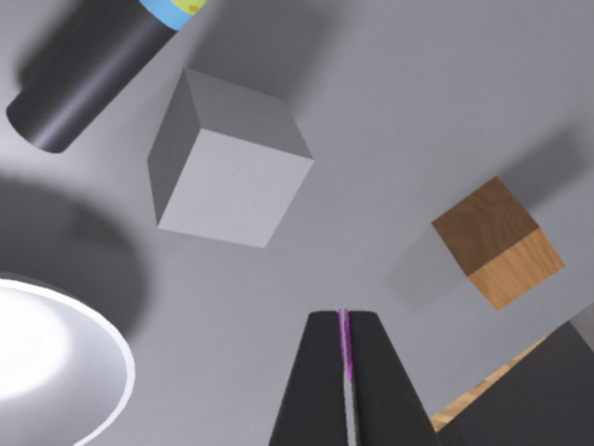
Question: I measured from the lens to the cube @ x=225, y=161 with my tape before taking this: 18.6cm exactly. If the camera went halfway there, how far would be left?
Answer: 9.3cm.

